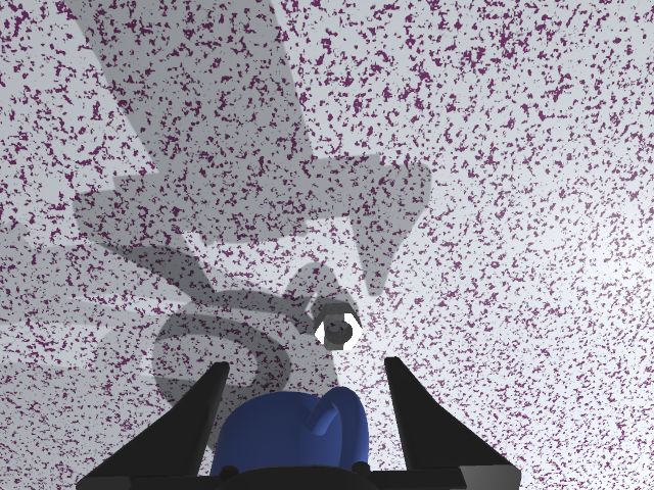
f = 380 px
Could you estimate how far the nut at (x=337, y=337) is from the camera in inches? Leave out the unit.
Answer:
7.1
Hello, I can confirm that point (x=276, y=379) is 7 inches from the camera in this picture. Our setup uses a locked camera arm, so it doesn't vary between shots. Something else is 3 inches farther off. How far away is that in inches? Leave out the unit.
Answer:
10
